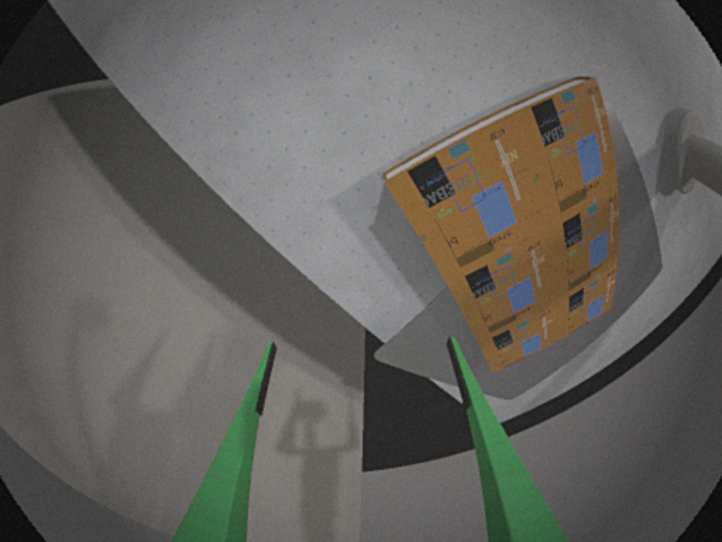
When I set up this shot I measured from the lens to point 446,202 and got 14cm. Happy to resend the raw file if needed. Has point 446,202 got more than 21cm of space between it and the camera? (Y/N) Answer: N.
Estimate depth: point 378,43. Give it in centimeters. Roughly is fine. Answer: The depth is 10cm.
